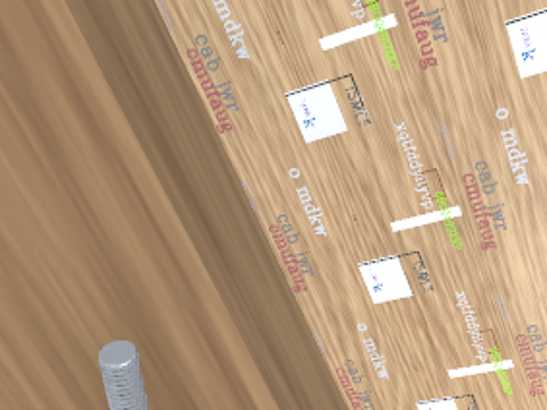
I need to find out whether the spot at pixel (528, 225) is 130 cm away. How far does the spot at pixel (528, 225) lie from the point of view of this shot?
79.7 cm
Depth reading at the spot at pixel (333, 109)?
76.4 cm
